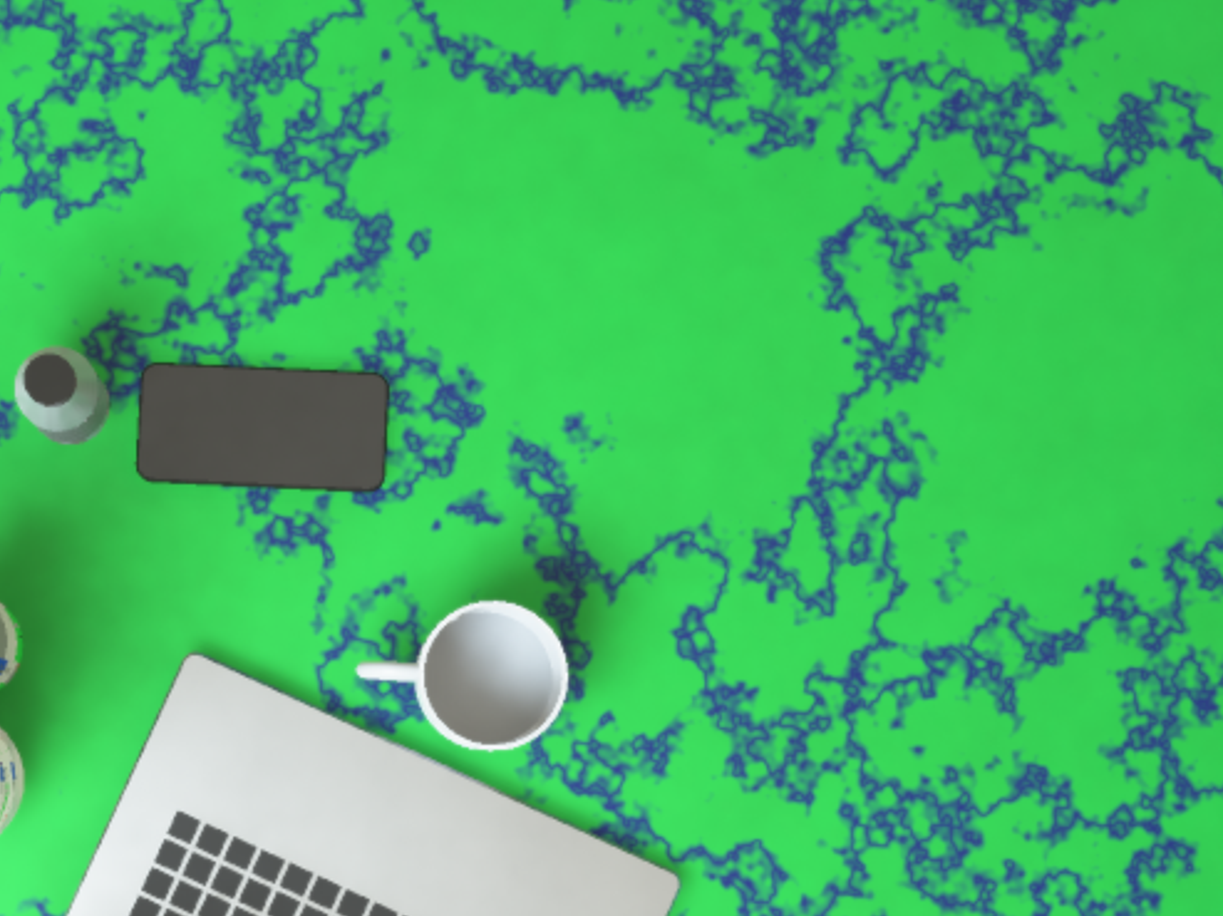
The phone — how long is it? 0.5ft
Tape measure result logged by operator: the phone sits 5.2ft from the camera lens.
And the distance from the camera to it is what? 5.2ft
